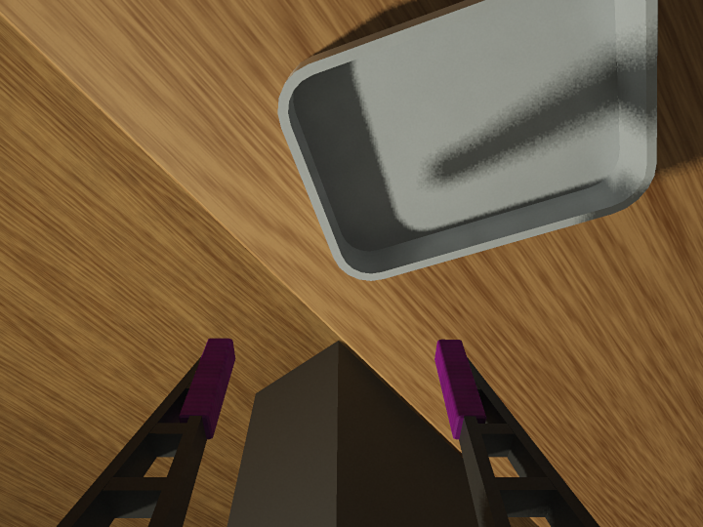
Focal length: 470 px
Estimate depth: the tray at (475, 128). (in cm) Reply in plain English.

About 17.6 cm from the camera.

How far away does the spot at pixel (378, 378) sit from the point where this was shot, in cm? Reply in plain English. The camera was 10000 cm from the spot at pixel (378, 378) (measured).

It looks closer to 139.8 cm, so I'd double-check that 10000 cm.

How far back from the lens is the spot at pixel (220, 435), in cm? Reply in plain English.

152 cm.

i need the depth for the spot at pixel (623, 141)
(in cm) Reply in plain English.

17.7 cm from the camera.

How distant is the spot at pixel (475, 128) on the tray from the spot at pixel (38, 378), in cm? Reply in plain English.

They're about 159.7 cm apart.

